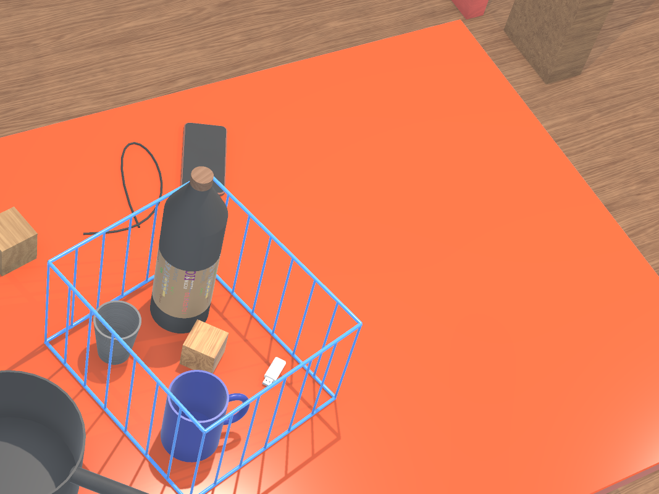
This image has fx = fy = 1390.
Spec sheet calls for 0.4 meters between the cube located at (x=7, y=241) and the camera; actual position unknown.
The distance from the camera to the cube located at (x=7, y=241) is 2 meters.
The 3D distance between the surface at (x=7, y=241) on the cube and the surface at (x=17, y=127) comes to 1.3 meters.
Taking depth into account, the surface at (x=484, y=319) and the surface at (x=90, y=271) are 0.6 meters apart.
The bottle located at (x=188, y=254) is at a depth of 1.9 meters.
